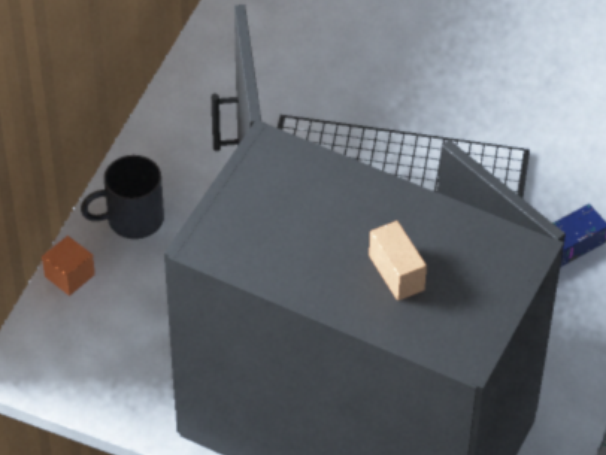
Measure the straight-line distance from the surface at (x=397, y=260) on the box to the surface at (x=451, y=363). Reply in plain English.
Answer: About 0.13 meters, straight-line.
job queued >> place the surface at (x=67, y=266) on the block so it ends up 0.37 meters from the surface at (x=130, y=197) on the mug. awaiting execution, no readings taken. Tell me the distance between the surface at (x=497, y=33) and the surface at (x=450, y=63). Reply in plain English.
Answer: That's roughly 0.09 meters.
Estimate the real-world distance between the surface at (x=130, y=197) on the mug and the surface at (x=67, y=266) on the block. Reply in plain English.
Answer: Approximately 0.17 meters.
